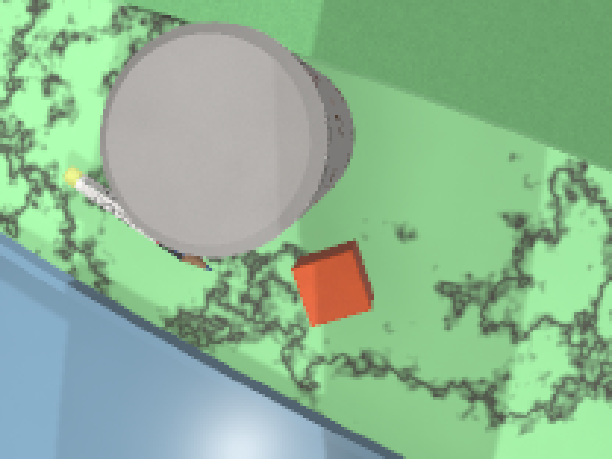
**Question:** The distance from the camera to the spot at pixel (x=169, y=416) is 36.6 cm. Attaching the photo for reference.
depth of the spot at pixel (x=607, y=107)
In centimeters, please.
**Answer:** 96 cm

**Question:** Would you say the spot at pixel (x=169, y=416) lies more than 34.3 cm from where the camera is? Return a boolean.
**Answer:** true

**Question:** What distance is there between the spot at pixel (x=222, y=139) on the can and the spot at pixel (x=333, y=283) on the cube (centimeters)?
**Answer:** 13.2 cm

